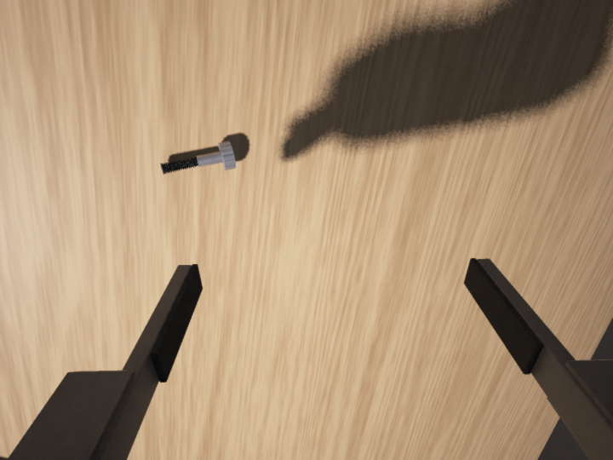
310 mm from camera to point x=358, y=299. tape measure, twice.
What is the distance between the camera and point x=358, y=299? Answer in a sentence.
The camera is 310 mm from point x=358, y=299.
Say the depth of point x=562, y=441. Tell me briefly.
Depth: 566 mm.
